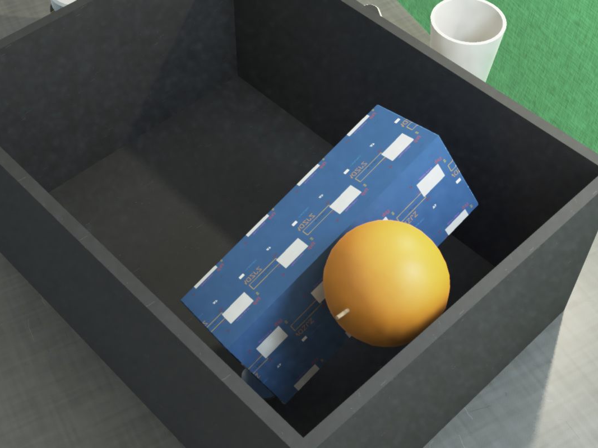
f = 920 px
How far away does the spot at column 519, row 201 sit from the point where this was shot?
70.3cm

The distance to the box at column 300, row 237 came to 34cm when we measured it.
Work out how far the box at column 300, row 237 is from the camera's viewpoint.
34cm

